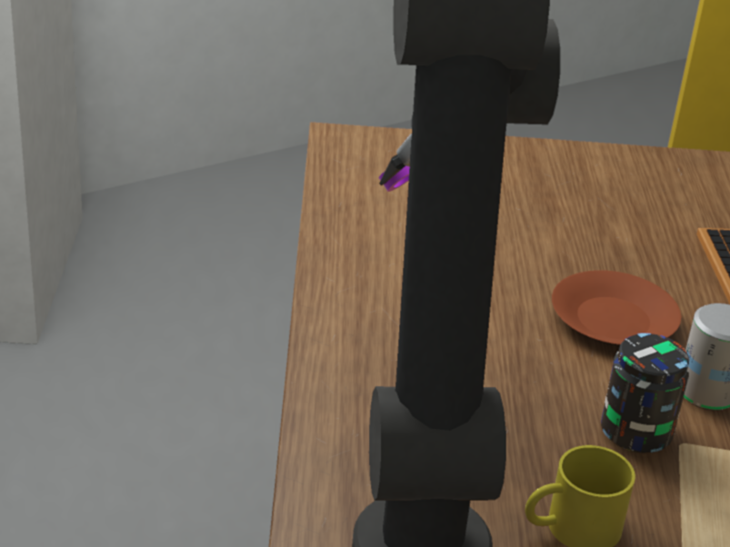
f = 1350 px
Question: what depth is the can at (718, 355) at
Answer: 5.1 ft

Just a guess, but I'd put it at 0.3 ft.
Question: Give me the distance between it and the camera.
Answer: 5.1 ft

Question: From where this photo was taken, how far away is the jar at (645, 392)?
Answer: 4.9 ft

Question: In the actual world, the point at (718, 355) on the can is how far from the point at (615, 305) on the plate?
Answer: 0.8 ft

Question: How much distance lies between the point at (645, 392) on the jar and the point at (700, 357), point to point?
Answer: 0.4 ft

